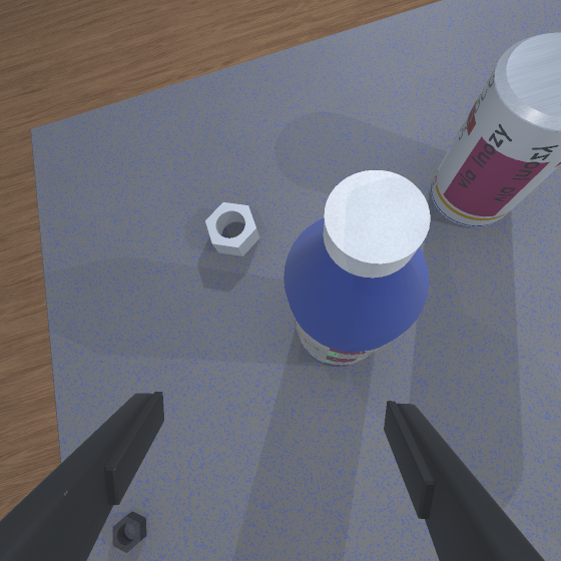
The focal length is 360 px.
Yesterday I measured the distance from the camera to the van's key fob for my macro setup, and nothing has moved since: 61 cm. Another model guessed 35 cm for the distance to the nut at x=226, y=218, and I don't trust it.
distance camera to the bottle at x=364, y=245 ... 10 cm
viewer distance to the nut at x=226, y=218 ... 30.9 cm
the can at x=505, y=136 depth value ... 20.3 cm
